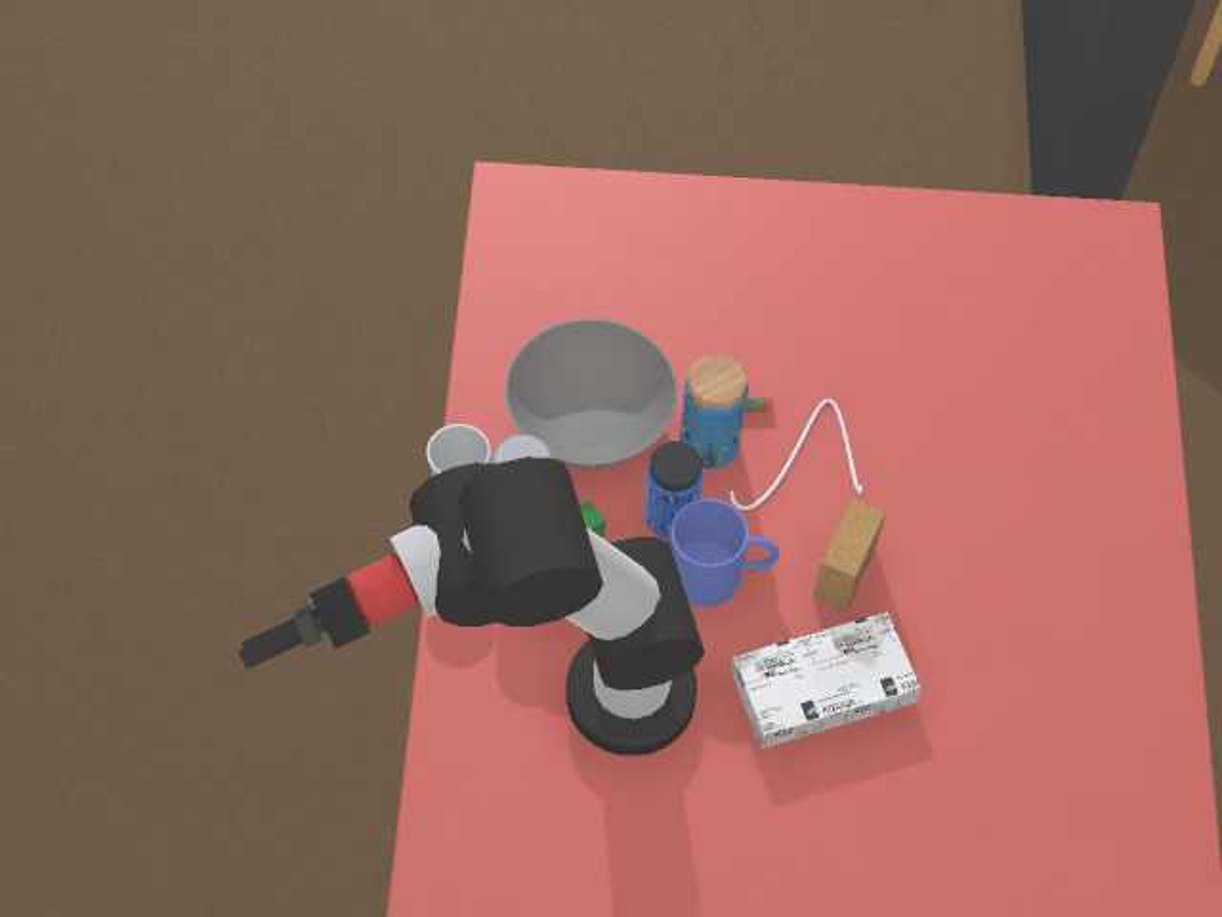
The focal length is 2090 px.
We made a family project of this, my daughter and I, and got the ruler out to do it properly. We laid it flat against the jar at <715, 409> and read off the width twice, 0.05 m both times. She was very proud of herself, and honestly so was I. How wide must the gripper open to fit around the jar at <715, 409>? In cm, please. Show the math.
Real size = 5.0 cm, as given
Answer: 5.0 cm
